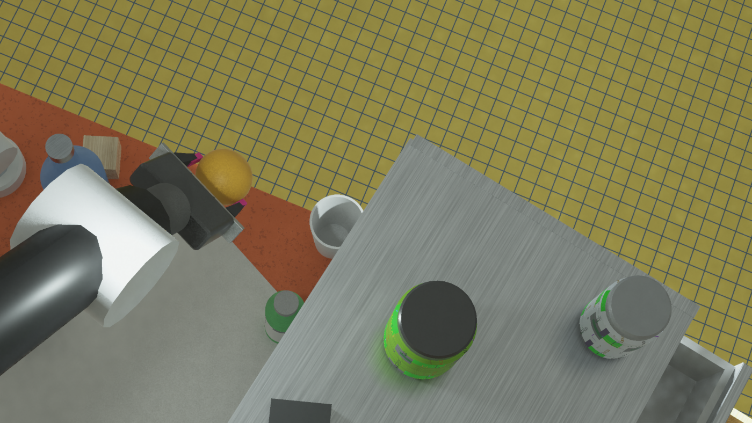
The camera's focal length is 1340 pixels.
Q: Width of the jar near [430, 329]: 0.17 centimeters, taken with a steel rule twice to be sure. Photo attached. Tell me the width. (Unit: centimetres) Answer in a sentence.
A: It looks closer to 7.1 centimeters, so I'd double-check that 0.17 centimeters.
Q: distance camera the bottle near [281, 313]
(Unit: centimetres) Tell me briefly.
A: Roughly 161.9 centimeters from the viewpoint.
